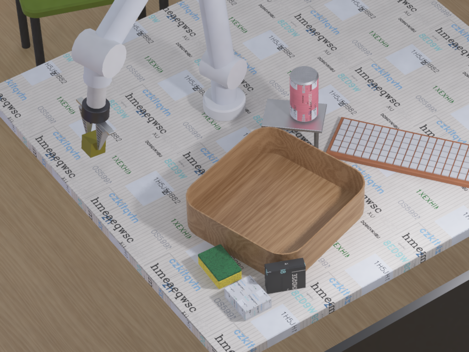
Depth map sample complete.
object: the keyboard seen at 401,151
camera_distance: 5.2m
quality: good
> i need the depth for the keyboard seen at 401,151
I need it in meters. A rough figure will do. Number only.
5.2
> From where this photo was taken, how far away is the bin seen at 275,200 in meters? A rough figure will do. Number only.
5.1
